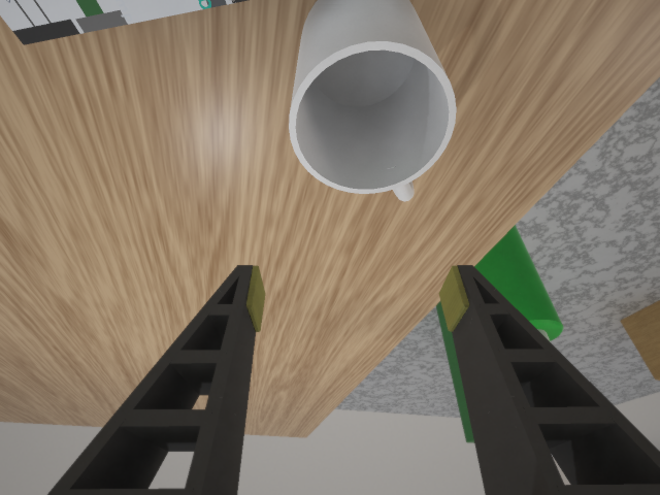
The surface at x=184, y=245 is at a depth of 35.3 cm.
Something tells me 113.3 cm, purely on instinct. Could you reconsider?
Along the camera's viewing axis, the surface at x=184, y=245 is 35.3 cm out.
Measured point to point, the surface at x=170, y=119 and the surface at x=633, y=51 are 30.4 cm apart.
